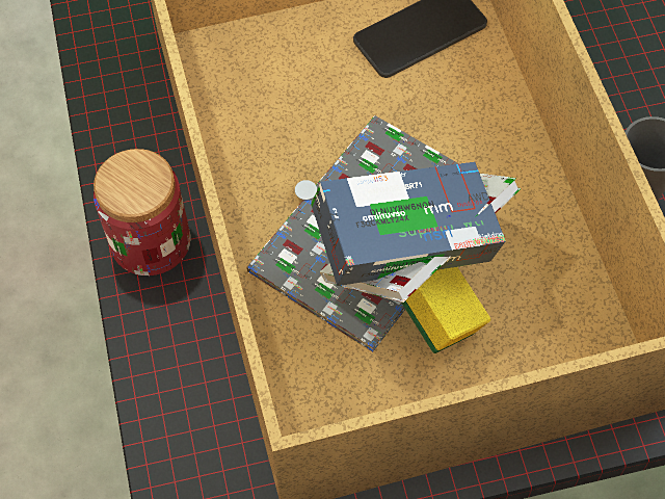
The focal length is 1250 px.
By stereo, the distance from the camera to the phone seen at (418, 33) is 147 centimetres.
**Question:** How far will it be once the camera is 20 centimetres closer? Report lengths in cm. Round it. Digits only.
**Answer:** 127

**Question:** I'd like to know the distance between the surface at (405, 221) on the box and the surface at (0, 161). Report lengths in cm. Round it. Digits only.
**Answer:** 142

